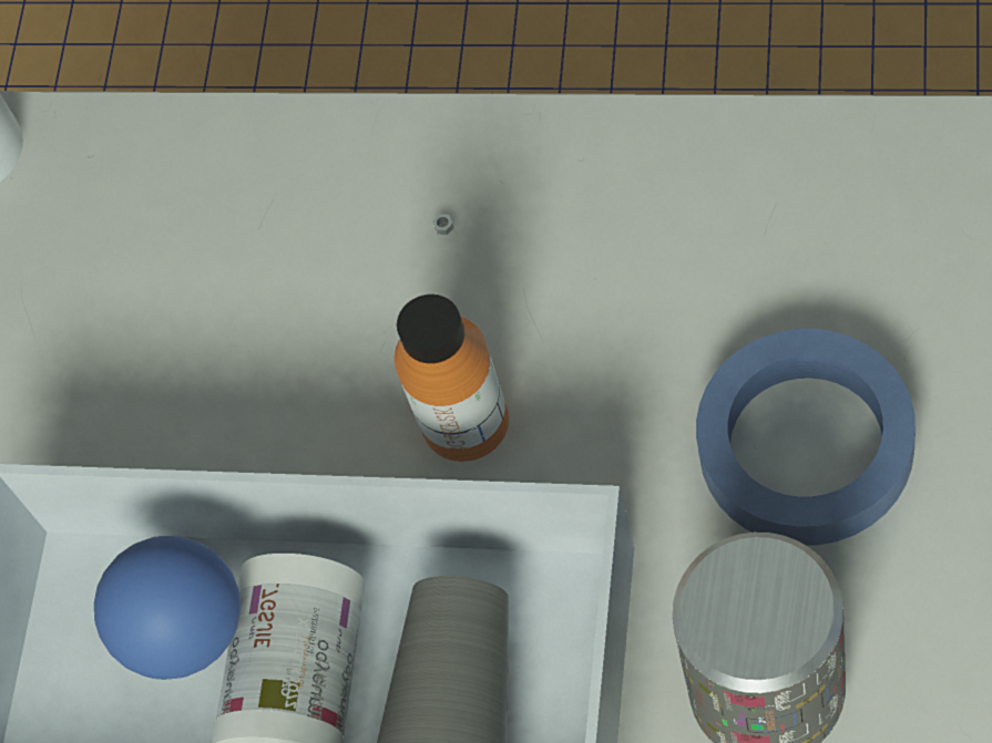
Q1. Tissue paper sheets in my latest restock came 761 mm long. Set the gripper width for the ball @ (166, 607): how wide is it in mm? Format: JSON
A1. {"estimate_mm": 64}

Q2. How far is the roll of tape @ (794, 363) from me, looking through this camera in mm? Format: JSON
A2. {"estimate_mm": 1130}

